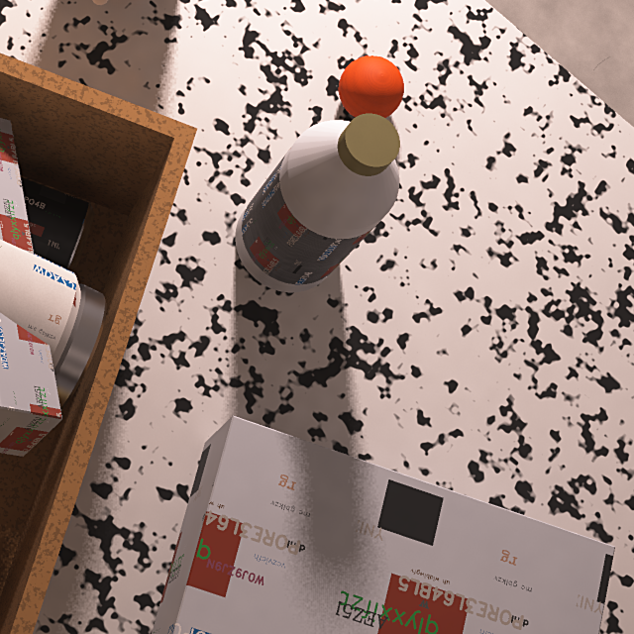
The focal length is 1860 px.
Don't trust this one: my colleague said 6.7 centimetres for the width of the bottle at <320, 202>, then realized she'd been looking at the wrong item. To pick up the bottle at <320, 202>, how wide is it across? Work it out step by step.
Distance from the camera ≈ 100.6 cm
Endpoints: (280, 160), (362, 238)
Size in pixels = sqrt((362 - 280)^2 + (238 - 160)^2) = 113 px
Real size = distance from the camera * size in pixels / focal length = 100.6 * 113 / 1860 = 6.1 cm
